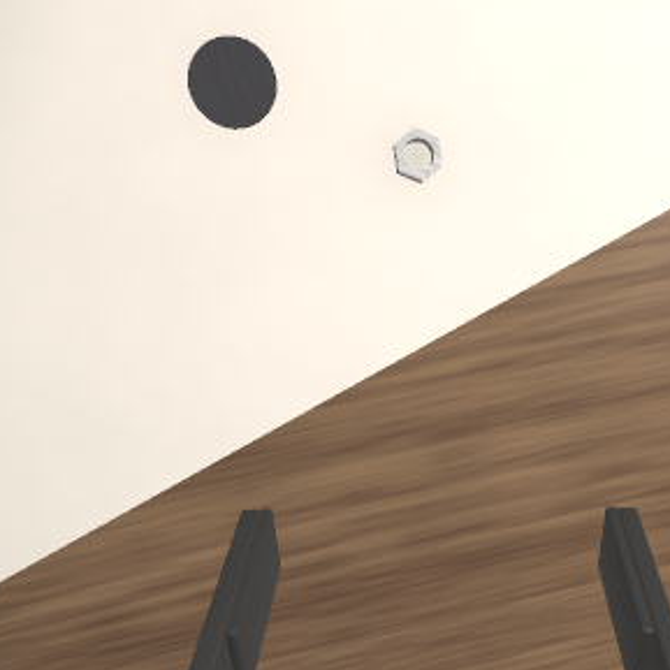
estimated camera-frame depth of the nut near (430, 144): 225 mm
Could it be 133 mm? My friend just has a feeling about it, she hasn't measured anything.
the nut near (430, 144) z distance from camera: 225 mm
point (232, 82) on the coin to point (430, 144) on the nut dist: 57 mm
